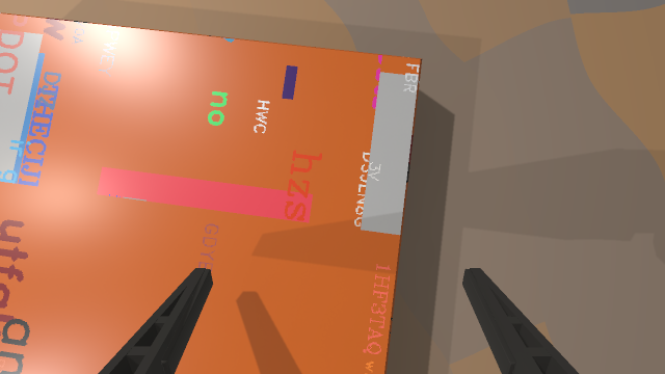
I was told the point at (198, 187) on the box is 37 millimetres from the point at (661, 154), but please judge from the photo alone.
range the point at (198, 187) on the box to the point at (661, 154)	198 millimetres
